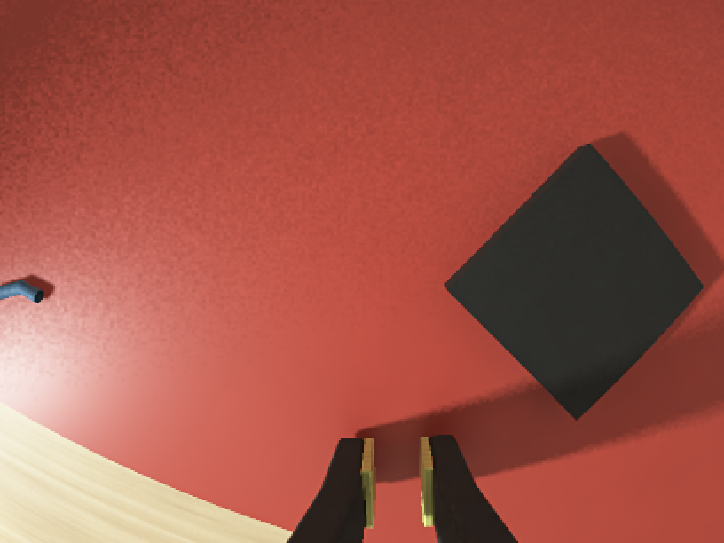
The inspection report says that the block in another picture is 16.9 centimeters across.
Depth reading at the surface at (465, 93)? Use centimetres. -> 11.9 centimetres
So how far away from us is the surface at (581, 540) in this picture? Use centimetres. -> 13.4 centimetres
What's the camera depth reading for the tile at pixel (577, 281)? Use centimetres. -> 11.5 centimetres
